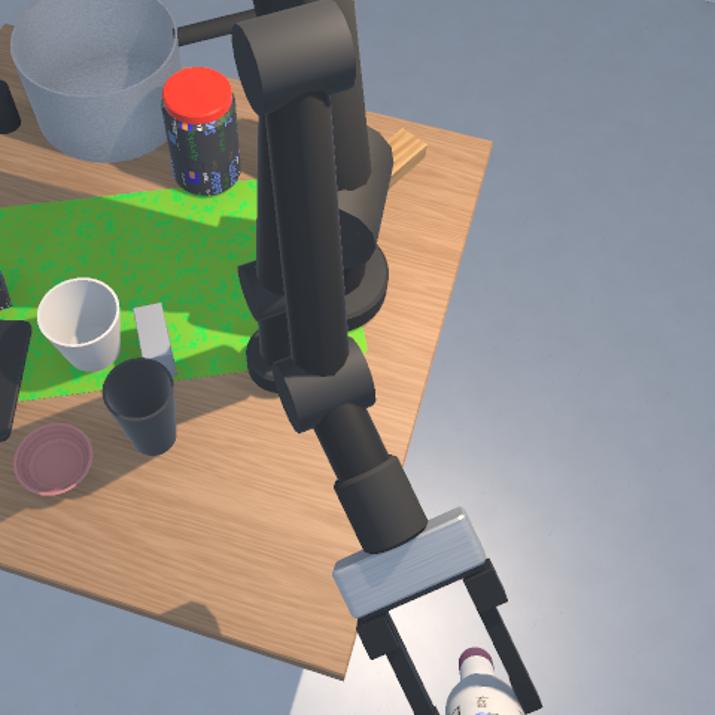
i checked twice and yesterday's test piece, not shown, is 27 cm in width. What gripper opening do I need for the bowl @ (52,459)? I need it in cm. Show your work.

Depth ~ 89.8 cm
Endpoints: (14, 459), (91, 459)
Apparent size = 91 - 14 = 77 px
Focal length ~ 870 px
Actual size = depth * apparent size / focal length = 89.8 * 77 / 870 = 7.9 cm
